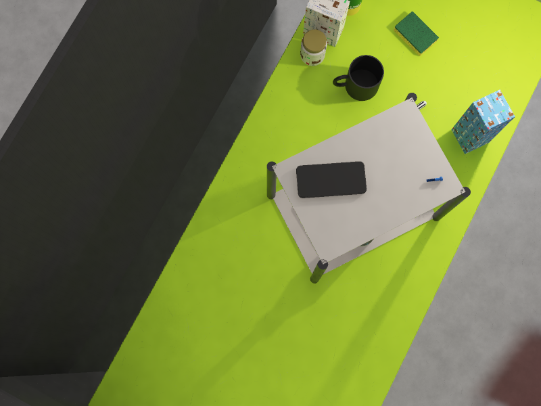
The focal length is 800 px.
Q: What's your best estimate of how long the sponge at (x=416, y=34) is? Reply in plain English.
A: I'd say 0.1 m.
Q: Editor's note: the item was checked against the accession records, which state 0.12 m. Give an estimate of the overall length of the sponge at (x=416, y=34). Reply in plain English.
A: It's 0.12 m long.
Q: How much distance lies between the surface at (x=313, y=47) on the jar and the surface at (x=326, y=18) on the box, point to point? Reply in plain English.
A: Straight line: 0.09 m.
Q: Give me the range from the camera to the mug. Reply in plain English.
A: 2.42 m from the camera.
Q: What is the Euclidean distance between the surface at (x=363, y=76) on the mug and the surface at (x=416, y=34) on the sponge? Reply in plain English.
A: It comes to 0.21 m.
